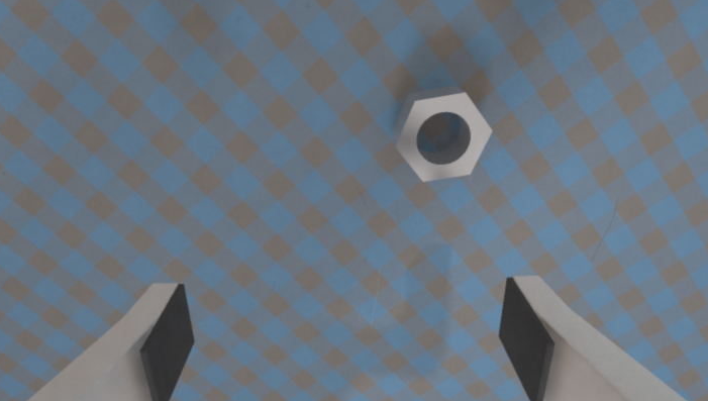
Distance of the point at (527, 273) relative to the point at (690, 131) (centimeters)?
Around 8.8 centimeters
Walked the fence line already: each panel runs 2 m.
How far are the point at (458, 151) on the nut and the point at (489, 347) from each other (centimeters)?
Around 11.2 centimeters
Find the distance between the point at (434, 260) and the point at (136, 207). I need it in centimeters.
Around 13.8 centimeters
